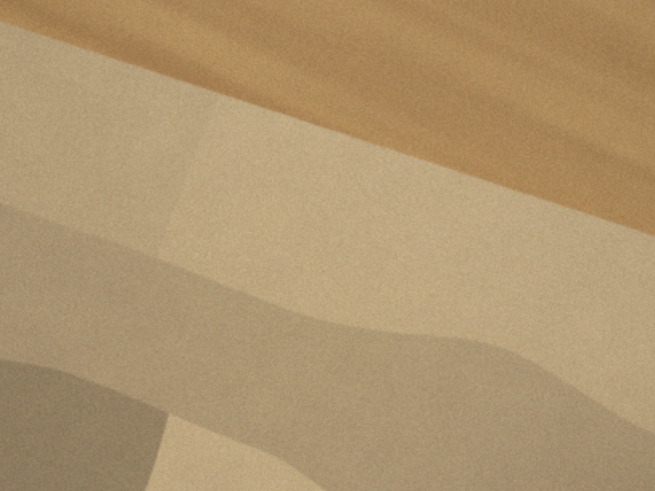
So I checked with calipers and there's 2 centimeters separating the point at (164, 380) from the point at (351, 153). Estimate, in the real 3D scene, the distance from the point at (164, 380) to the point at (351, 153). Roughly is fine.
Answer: 2 centimeters
